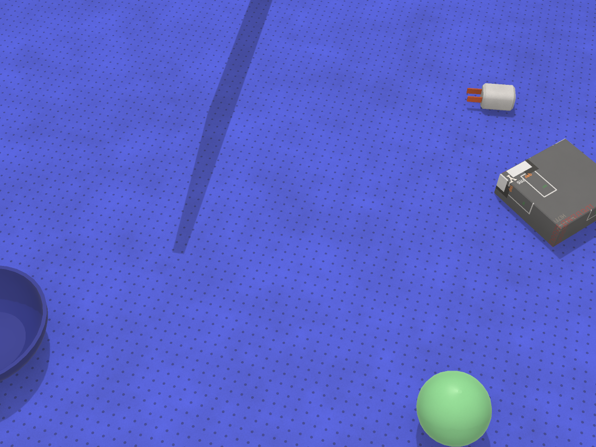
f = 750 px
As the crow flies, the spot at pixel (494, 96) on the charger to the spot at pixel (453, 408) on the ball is 367 mm.
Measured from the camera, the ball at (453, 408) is 518 mm away.
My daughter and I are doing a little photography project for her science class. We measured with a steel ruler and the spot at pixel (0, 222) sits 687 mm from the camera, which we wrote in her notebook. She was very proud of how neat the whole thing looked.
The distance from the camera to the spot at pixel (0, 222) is 687 mm.
